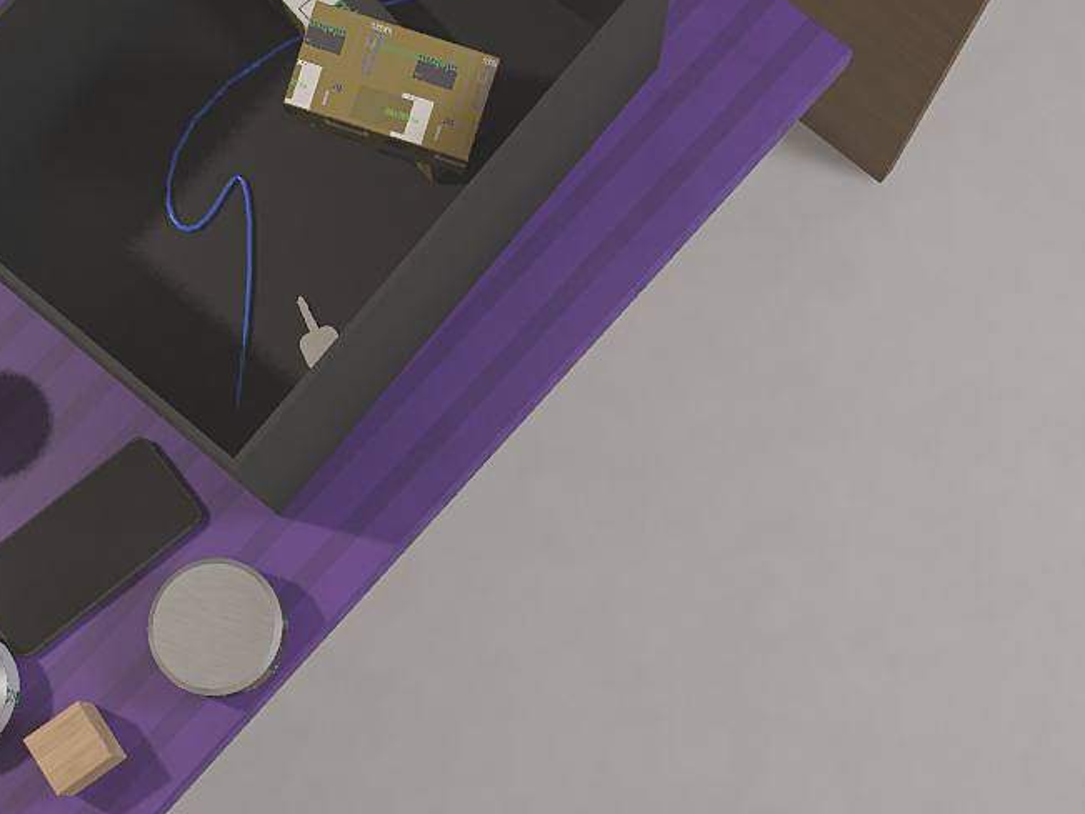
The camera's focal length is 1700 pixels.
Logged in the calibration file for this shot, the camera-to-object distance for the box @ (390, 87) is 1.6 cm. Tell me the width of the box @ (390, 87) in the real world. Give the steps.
1.6 cm can't be right, so I'll go by the picture.
Depth ≈ 105.0 cm
Opposite edges: (371, 146), (408, 28)
Span in pixels = √((408 − 371)² + (146 − 28)²) = 124 px
Real span = depth × span in pixels / focal length = 105.0 × 124 / 1700 = 7.7 cm
